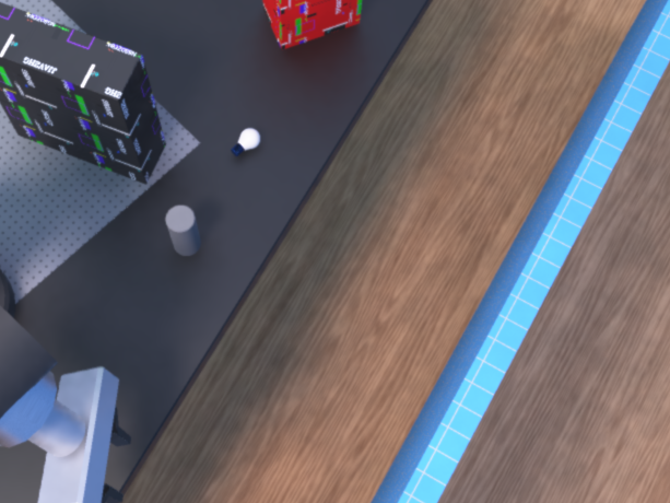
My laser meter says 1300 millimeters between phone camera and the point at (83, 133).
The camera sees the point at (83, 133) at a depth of 1300 millimeters.
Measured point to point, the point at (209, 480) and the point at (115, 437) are 870 millimeters apart.
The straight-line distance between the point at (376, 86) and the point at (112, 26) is 383 millimeters.
